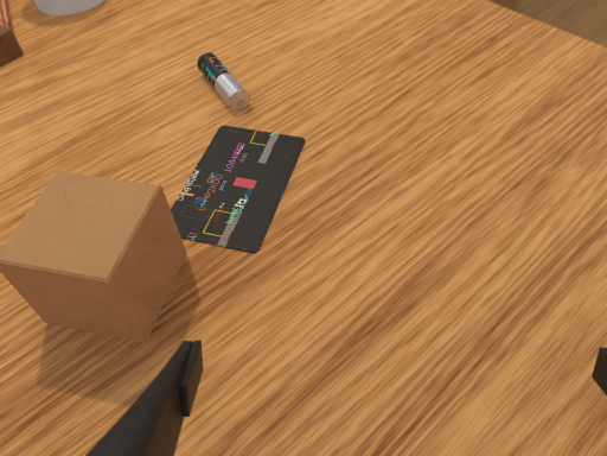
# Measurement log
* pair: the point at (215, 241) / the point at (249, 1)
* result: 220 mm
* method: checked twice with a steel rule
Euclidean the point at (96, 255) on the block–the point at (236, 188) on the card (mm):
92
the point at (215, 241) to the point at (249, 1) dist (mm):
220
